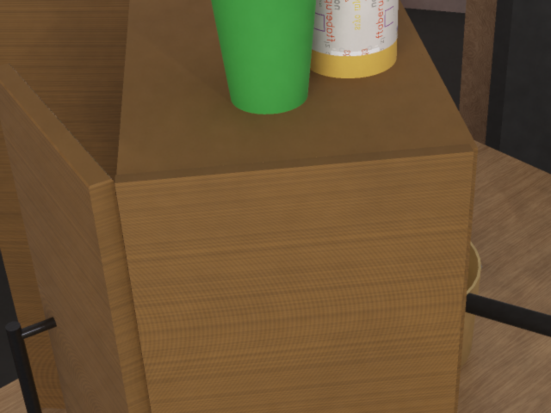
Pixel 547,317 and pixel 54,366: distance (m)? 0.533
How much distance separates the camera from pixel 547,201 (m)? 1.439
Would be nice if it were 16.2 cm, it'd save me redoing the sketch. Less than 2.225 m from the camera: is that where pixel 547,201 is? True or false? true
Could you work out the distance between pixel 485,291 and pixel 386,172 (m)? 0.784
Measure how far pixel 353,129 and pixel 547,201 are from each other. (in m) 0.951
